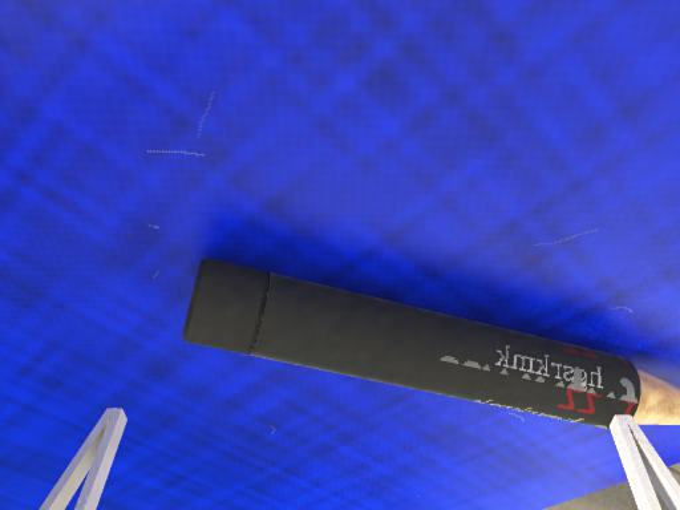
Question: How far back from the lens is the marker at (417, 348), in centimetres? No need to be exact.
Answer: 12 cm

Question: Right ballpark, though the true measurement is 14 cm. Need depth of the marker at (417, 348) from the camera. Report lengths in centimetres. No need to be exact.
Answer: 14 cm

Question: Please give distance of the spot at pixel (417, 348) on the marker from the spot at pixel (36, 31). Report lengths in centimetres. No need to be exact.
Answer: 10 cm

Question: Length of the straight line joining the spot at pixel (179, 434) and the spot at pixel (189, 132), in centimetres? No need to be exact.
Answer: 12 cm

